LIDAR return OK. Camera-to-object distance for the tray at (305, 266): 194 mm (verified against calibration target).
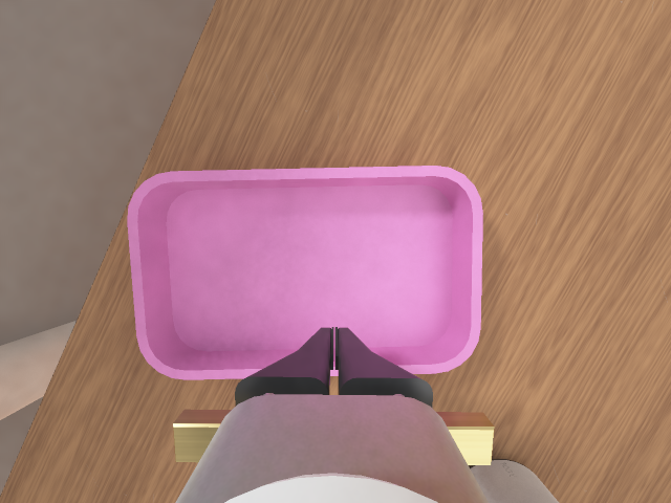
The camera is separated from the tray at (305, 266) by 194 mm.
